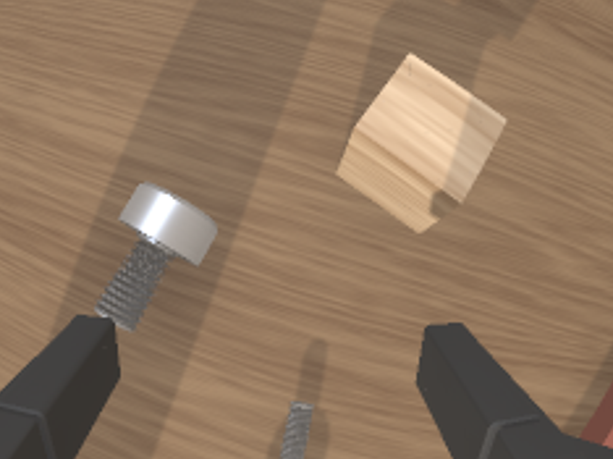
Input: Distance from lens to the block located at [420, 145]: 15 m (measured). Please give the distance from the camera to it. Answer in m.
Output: It looks closer to 0.13 m, so I'd double-check that 15 m.
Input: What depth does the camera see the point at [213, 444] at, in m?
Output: 0.146 m.
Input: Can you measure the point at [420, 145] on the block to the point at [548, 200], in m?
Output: 0.082 m.
